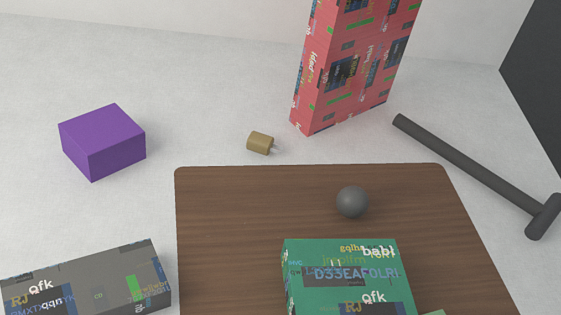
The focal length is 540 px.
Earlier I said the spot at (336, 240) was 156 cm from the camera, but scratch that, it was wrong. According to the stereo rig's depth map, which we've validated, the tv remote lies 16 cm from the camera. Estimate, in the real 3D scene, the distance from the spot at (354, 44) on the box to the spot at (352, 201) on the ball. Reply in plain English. The 3D distance between the spot at (354, 44) on the box and the spot at (352, 201) on the ball comes to 25 cm.
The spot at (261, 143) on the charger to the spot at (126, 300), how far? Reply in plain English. A string stretched from the spot at (261, 143) on the charger to the spot at (126, 300) would measure 34 cm.
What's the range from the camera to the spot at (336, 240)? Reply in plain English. The z-distance from the camera to the spot at (336, 240) is 71 cm.
